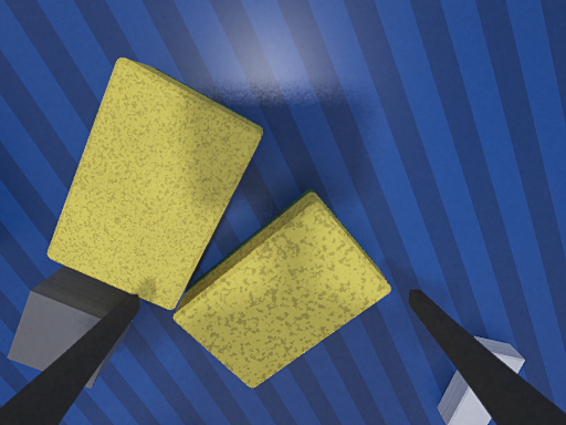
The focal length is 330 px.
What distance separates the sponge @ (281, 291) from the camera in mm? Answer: 152
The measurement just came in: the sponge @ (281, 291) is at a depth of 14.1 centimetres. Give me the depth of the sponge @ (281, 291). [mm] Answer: 141
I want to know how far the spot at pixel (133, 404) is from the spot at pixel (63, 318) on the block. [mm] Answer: 89
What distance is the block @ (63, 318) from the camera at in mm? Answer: 131
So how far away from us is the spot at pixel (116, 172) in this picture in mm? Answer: 119
